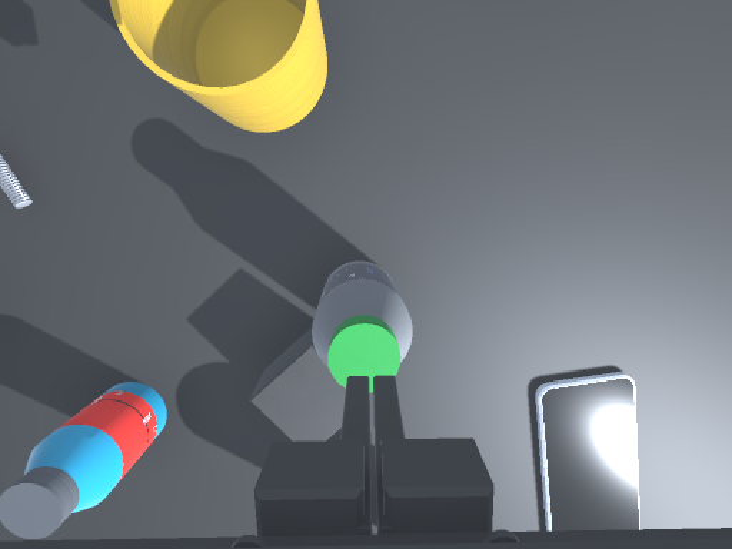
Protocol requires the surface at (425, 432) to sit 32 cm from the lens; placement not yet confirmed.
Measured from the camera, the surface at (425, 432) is 30.7 cm away.
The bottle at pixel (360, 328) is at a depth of 17.2 cm.
